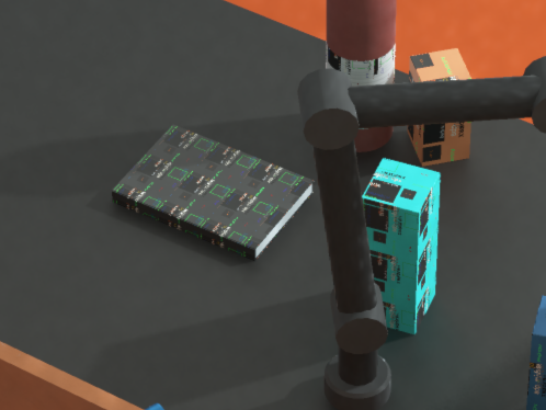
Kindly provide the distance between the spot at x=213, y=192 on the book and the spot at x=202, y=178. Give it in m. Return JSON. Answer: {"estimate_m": 0.03}
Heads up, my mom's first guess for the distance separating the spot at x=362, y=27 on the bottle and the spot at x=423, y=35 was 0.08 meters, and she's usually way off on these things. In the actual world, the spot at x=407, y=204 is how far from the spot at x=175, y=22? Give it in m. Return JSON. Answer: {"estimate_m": 0.68}
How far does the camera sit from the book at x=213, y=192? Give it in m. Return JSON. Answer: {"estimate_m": 3.59}
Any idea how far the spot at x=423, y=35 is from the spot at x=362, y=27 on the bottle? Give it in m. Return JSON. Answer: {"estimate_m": 1.74}
